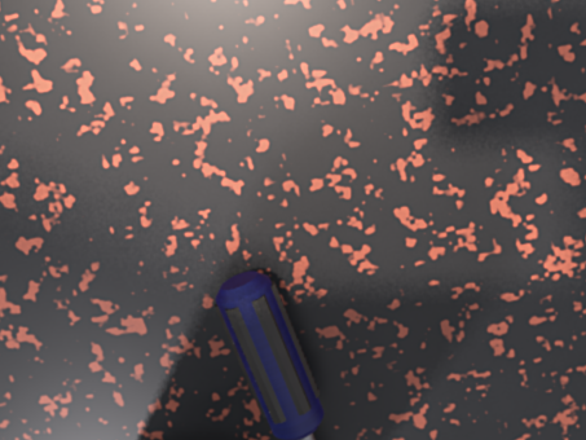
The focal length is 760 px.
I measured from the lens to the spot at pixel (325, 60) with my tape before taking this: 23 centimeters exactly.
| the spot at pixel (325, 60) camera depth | 23 centimeters. |
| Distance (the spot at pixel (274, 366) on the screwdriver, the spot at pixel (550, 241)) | 9.8 centimeters. |
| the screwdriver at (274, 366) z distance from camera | 24.2 centimeters. |
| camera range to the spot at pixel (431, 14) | 22.4 centimeters. |
